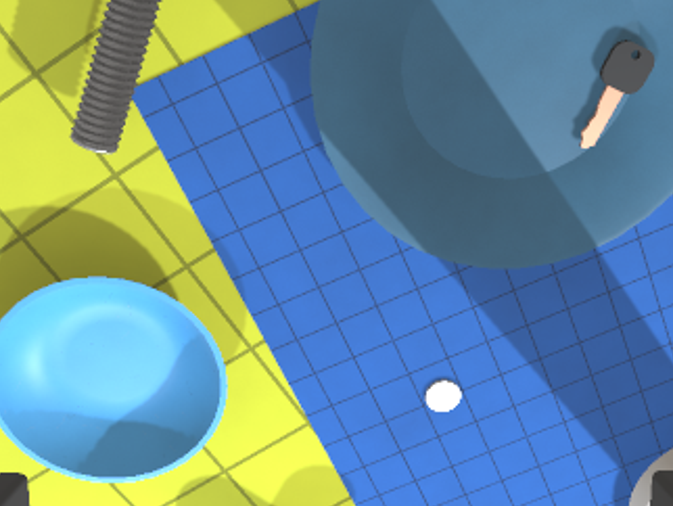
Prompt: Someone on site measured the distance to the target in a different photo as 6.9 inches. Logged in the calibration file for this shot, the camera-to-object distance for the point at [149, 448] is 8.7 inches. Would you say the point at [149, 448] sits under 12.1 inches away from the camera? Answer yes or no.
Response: yes

